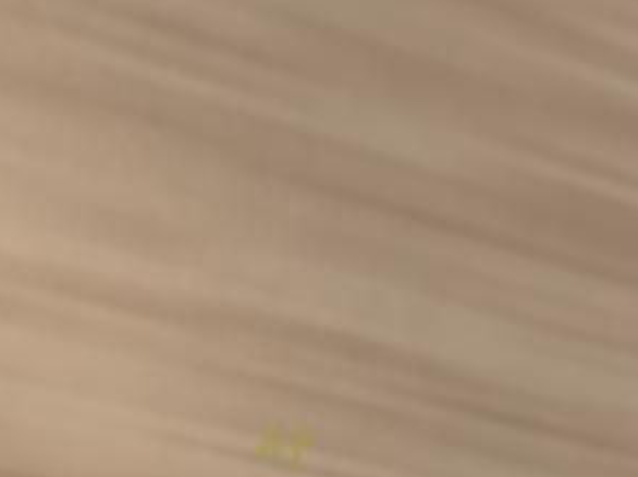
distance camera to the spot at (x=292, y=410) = 8.8 cm
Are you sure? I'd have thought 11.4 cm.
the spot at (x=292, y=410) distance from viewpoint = 8.8 cm
